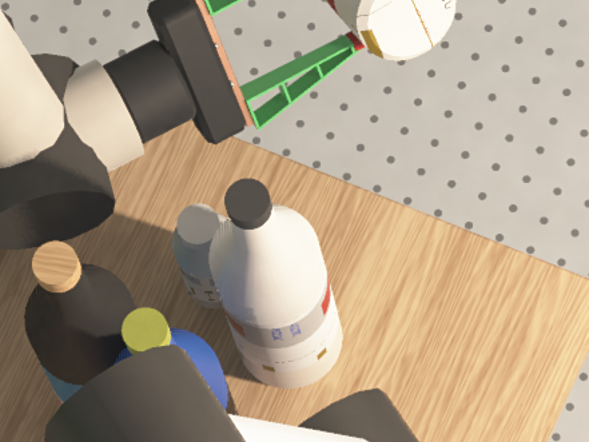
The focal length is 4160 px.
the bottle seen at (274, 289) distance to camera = 280 centimeters
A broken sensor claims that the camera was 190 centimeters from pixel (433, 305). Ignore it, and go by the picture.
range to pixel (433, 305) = 300 centimeters
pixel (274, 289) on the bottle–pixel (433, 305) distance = 23 centimeters
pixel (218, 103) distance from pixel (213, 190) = 15 centimeters
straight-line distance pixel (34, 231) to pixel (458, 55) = 92 centimeters
